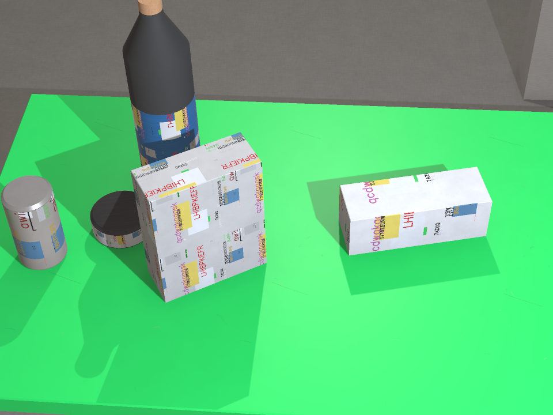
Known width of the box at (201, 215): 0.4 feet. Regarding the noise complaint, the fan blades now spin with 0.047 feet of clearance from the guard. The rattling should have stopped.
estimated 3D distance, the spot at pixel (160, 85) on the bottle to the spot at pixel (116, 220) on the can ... 0.5 feet.
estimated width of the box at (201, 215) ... 0.4 feet.
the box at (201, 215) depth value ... 3 feet.
